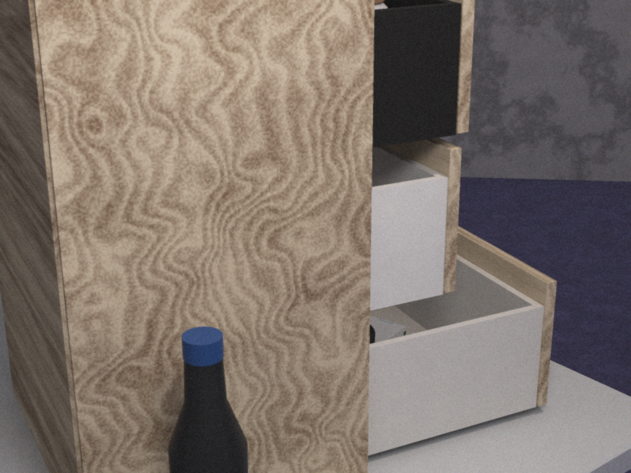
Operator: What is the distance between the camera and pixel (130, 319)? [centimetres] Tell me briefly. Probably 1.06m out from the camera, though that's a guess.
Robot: Relative to the camera, pixel (130, 319) sits at a depth of 82 centimetres.
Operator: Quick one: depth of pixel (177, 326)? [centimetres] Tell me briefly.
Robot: Pixel (177, 326) has a depth from the camera of 84.1 centimetres.
